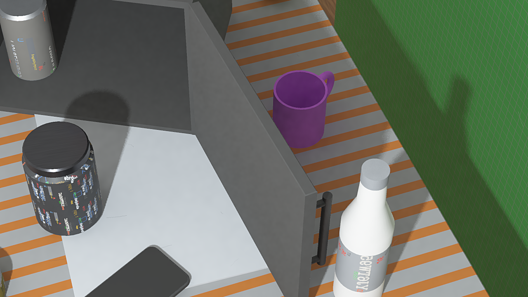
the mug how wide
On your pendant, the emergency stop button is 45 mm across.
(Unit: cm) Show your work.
Distance from the camera ≈ 137.6 cm
Opposite edges: (273, 108), (325, 110)
Span in the image = √((325 − 273)² + (110 − 108)²) = 52 px
Focal length ≈ 1040 px
Real span = distance from the camera × span in the image ÷ focal length = 137.6 × 52 ÷ 1040 = 6.9 cm
